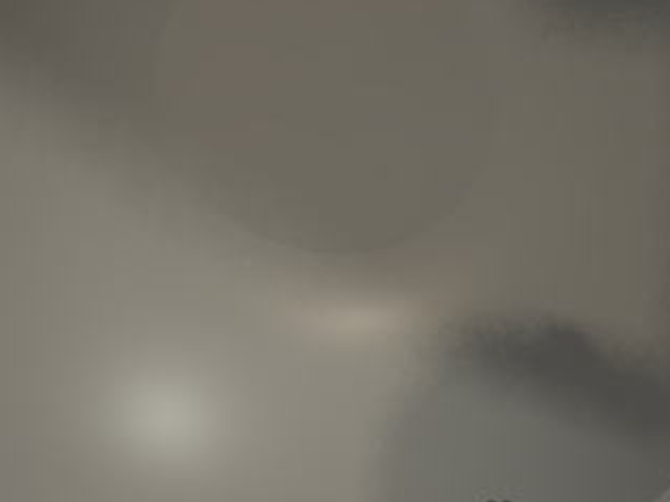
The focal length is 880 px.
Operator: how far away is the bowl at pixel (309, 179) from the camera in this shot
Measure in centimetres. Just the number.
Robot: 20
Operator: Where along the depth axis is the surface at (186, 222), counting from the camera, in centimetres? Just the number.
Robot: 21
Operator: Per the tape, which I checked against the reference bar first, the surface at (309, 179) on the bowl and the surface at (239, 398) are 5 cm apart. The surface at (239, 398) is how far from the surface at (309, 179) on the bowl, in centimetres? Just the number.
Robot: 5
